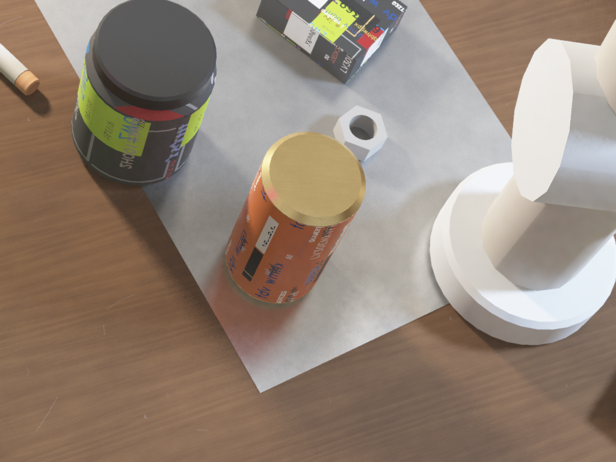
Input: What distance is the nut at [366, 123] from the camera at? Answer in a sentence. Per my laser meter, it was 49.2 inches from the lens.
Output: Relative to the camera, the nut at [366, 123] sits at a depth of 49.2 inches.
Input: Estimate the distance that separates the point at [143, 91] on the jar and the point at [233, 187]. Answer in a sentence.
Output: As the crow flies, the point at [143, 91] on the jar to the point at [233, 187] is 6.1 inches.
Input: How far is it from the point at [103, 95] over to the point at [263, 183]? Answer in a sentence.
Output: A straight line from the point at [103, 95] to the point at [263, 183] would be 5.3 inches long.
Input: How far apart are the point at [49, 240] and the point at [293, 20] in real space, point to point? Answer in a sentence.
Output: The vector from the point at [49, 240] to the point at [293, 20] has a length of 10.9 inches.
